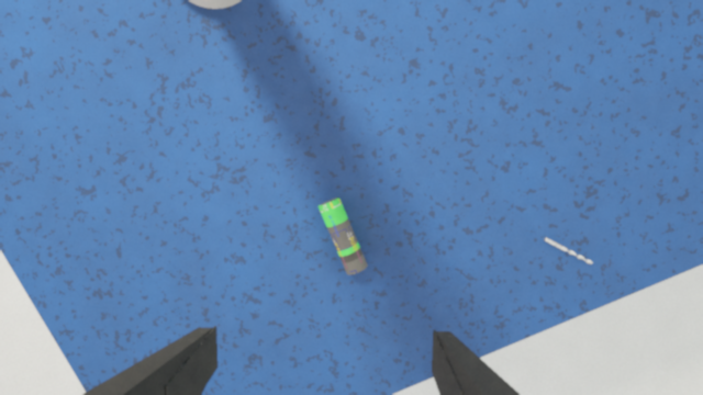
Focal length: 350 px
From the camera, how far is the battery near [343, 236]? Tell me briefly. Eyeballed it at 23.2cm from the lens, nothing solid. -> Approximately 31.6cm.
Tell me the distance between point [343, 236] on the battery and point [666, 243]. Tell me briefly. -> About 30.4cm, straight-line.
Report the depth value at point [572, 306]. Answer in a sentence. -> It's about 34cm away.
